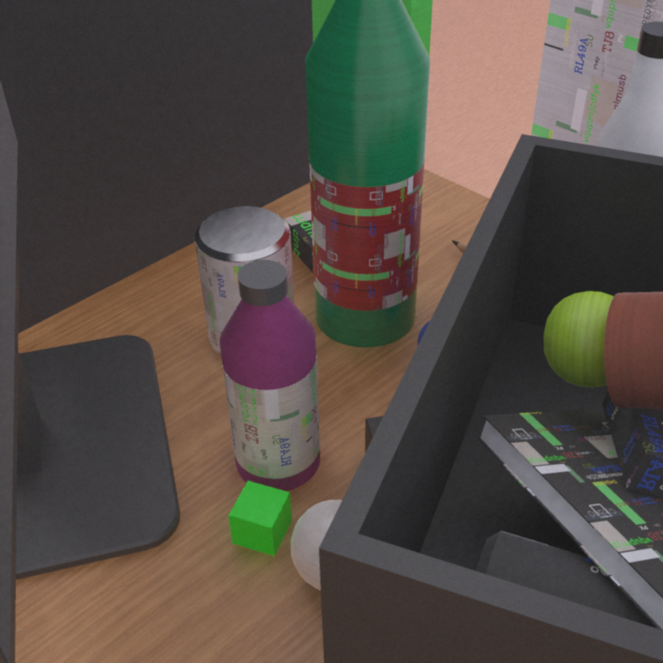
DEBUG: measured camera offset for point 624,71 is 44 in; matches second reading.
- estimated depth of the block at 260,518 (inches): 22.2
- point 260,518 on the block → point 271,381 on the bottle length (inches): 3.6
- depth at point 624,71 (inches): 44
